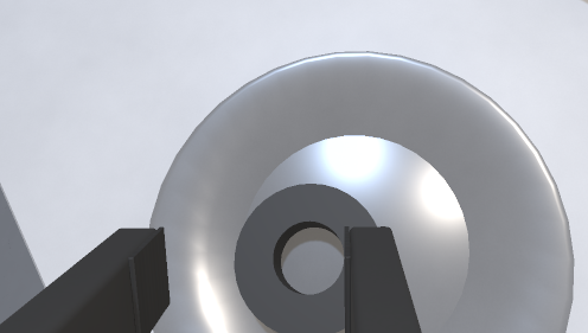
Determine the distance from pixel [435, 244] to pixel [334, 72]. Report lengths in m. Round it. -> 0.1 m.
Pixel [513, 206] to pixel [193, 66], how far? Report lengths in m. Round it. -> 0.19 m.
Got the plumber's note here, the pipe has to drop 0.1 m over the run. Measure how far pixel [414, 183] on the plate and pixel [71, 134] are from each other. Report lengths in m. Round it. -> 0.19 m.
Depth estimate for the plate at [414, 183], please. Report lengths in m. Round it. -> 0.23 m.
